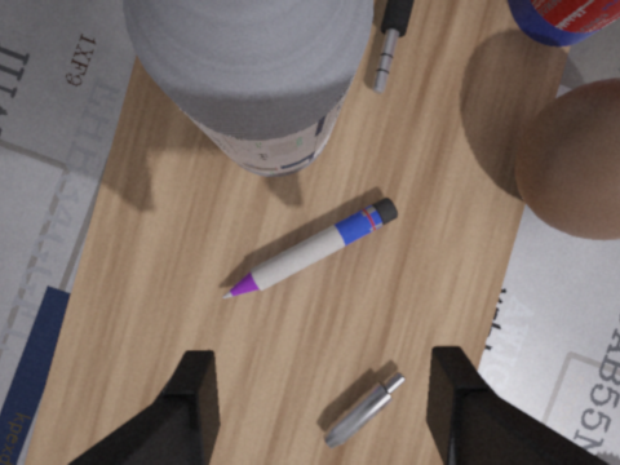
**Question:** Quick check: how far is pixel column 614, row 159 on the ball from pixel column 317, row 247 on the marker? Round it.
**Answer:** 12 centimeters

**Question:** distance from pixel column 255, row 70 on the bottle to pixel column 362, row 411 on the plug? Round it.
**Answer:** 16 centimeters

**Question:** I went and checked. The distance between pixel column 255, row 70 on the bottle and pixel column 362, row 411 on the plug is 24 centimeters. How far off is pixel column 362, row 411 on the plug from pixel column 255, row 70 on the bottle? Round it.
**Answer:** 24 centimeters

